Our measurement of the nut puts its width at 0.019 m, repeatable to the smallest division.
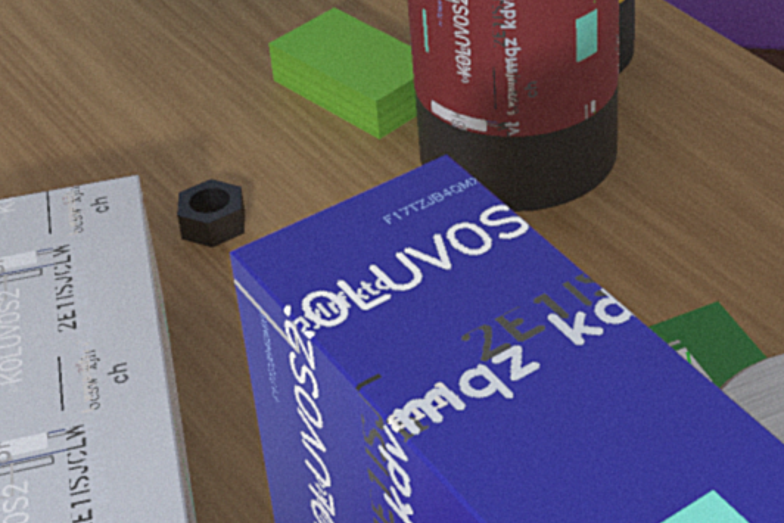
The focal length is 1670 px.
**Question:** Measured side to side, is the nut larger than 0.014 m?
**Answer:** Yes.

